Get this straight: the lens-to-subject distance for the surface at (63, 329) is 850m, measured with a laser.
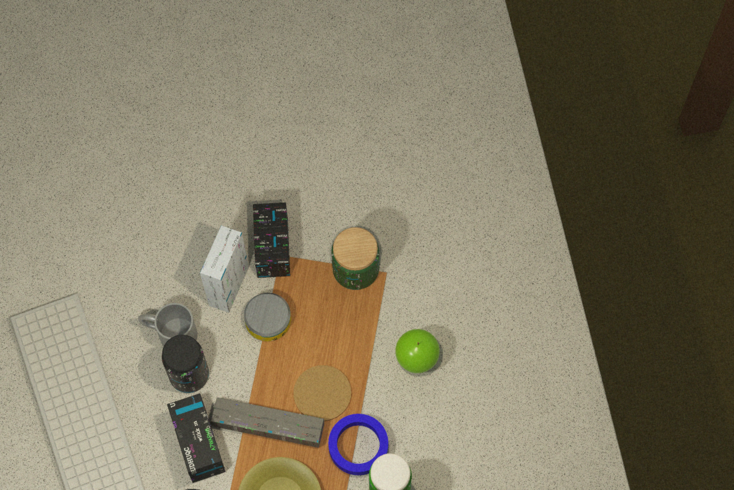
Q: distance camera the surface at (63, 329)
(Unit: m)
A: 850m can't be right. It looks like about 2.81m.
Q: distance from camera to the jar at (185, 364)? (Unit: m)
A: about 2.66m
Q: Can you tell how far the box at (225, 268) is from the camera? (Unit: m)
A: about 2.69m
